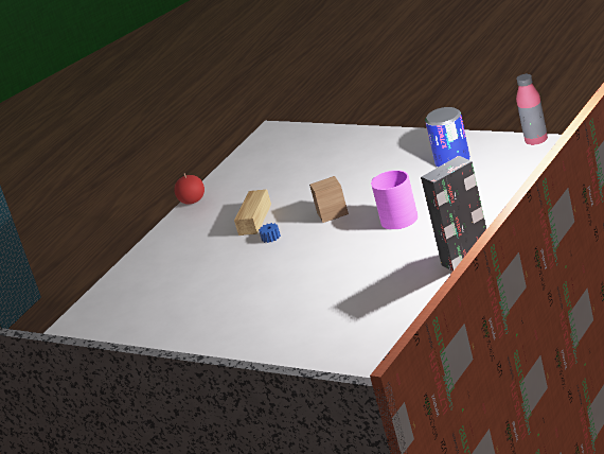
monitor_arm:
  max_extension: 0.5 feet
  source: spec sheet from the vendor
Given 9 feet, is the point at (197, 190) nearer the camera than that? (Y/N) N.
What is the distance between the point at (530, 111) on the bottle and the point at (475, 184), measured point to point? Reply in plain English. I get 1.3 feet.
